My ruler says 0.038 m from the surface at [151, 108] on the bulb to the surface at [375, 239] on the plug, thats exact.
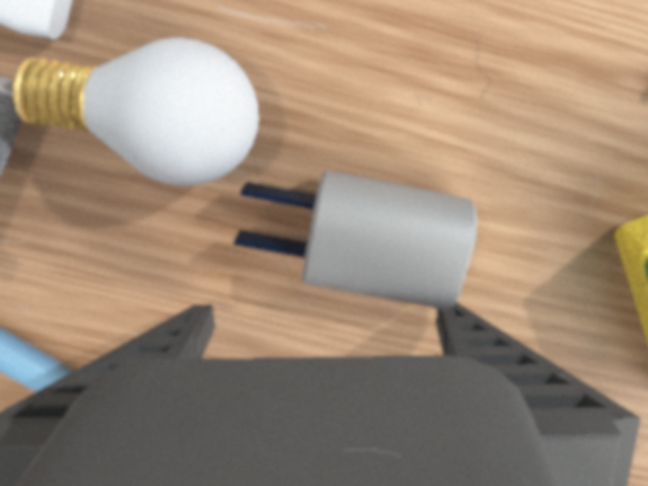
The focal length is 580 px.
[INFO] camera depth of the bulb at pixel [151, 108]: 0.079 m.
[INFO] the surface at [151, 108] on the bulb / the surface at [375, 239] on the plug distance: 0.038 m.
